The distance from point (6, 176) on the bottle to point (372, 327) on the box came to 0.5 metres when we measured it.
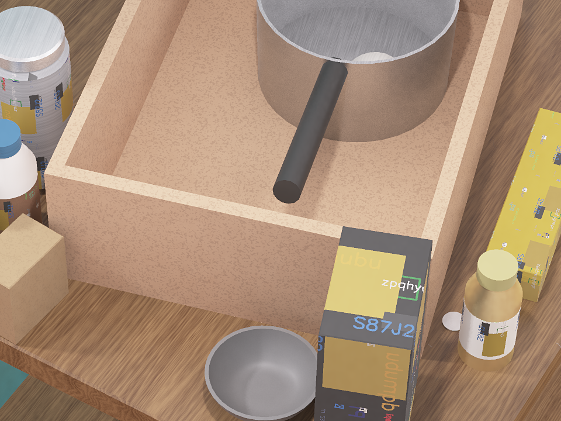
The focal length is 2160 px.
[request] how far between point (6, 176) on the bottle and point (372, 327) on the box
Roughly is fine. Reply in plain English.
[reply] Measured point to point, point (6, 176) on the bottle and point (372, 327) on the box are 0.5 metres apart.
